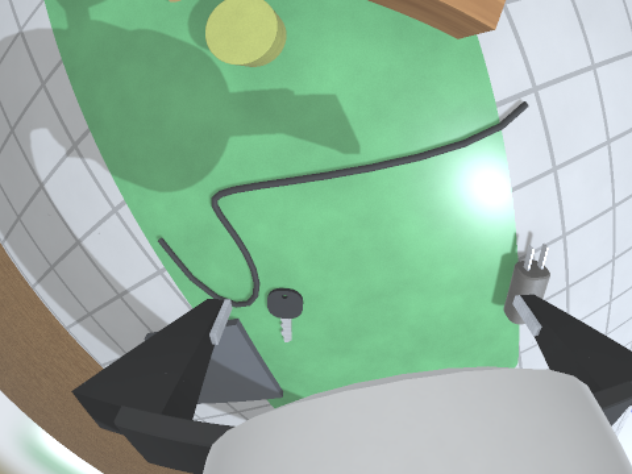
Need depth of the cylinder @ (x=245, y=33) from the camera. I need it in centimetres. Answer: 12.6 centimeters from the camera.
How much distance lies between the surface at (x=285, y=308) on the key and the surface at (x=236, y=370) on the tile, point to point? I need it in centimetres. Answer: Roughly 8.5 centimeters in a straight line.
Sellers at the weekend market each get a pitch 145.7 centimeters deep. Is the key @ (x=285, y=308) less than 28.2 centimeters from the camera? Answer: yes
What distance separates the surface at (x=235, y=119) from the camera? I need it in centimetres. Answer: About 17.5 centimeters.
